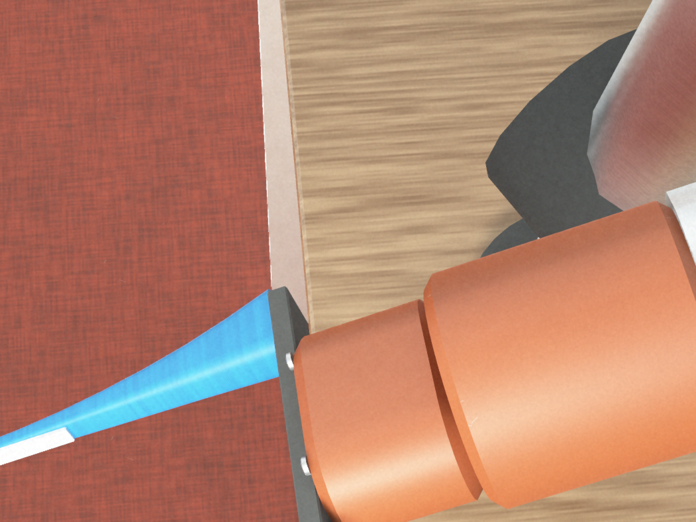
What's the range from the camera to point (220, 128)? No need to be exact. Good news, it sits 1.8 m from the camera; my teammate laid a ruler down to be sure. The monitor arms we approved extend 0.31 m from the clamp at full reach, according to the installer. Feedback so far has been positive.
1.8 m.
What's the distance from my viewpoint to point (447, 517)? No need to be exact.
About 0.82 m.
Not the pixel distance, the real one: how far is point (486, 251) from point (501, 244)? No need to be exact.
About 0.01 m.
